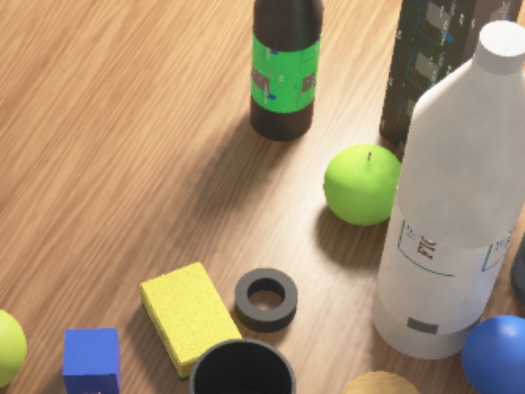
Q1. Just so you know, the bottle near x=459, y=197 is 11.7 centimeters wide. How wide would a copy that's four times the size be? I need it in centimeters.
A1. 46.8 cm

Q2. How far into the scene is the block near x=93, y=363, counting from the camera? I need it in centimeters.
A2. 113.4 cm

